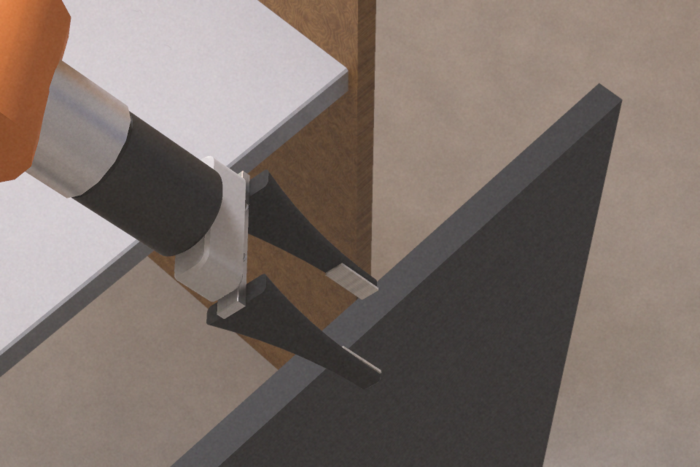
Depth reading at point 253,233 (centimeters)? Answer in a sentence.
The scene depth at point 253,233 is 93 centimeters.
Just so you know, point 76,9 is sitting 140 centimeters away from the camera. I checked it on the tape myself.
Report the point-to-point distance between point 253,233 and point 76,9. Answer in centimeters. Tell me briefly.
Straight-line distance, point 253,233 to point 76,9: 52.3 centimeters.
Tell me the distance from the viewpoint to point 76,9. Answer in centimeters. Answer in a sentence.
Along the camera's viewing axis, point 76,9 is 140 centimeters out.
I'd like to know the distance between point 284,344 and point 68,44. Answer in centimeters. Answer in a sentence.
Measured in 3D, the distance from point 284,344 to point 68,44 is 55.6 centimeters.
